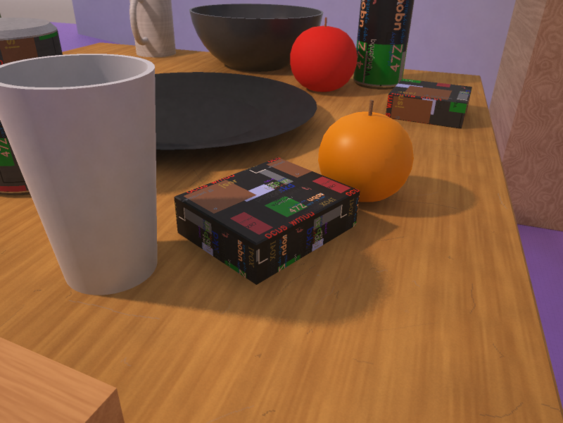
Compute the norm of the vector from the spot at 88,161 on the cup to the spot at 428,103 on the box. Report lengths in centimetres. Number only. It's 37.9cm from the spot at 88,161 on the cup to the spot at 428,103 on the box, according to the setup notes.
37.9
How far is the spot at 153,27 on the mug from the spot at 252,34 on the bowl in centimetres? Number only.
21.9
